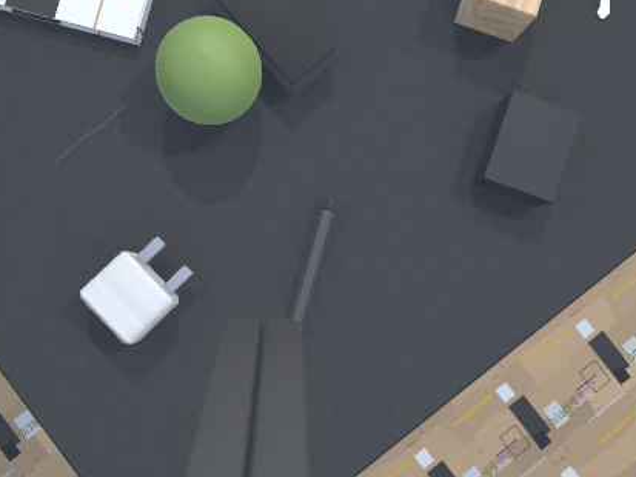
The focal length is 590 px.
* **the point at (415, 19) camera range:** 0.355 m
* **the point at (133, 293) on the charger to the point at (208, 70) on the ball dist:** 0.123 m
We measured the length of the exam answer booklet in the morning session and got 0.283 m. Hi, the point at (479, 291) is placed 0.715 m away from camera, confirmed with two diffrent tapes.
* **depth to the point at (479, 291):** 0.715 m
